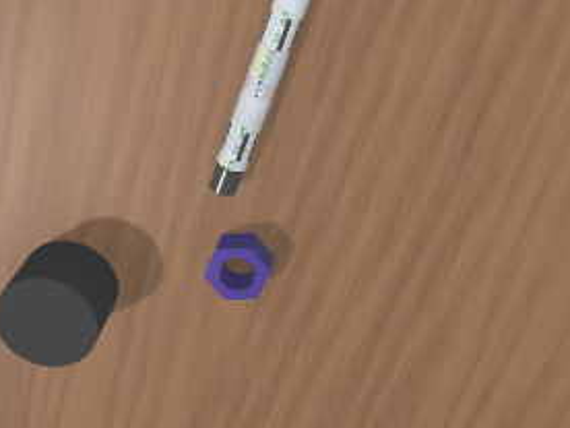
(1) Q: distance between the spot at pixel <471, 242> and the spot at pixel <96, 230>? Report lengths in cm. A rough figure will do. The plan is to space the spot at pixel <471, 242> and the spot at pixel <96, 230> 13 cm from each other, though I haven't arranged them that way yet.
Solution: 17 cm
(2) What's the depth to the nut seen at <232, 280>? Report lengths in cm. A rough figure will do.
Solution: 37 cm
